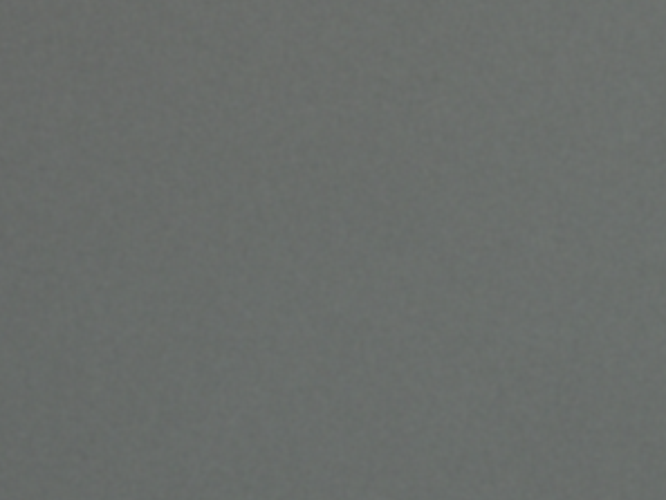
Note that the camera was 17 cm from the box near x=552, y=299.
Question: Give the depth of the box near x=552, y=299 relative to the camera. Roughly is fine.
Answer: Based on your figure, 17 cm.

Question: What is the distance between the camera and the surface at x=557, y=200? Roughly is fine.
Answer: It's 17 cm away.

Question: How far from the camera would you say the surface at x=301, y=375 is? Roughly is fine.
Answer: It's 17 cm away.

